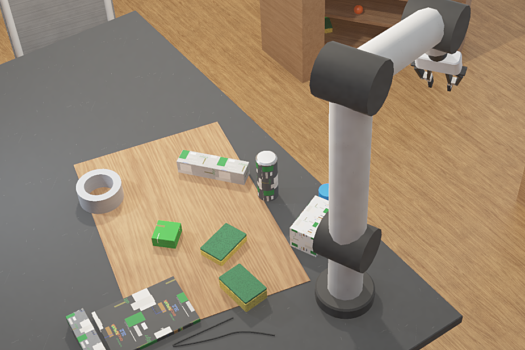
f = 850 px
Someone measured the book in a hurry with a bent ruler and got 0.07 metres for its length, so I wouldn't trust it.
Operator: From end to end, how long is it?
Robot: 0.21 metres or so.
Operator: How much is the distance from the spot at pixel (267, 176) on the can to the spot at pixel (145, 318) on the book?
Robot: My estimate is 0.46 metres.
